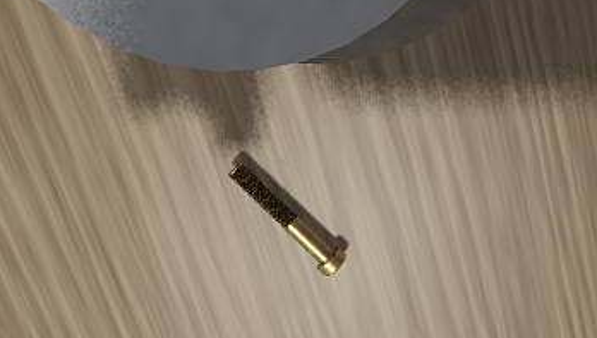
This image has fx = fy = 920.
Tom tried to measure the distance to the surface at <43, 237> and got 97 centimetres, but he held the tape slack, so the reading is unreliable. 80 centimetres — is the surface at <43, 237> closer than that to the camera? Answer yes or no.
Yes.
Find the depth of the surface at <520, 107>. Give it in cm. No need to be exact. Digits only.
18
